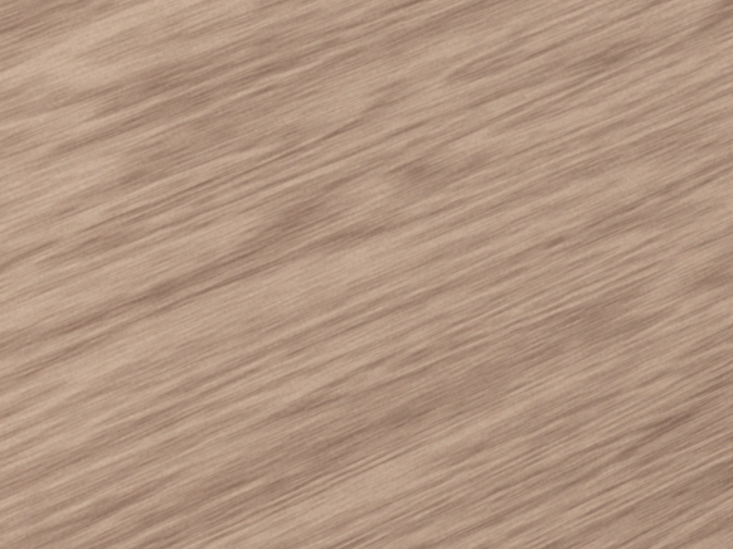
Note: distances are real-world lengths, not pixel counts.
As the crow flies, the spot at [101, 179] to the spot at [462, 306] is 130 mm.
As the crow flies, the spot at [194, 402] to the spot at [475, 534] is 114 mm.
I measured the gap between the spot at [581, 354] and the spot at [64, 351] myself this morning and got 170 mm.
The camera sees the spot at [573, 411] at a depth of 1138 mm.
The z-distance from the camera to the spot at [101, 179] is 1000 mm.
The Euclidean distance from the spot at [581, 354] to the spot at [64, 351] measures 170 mm.
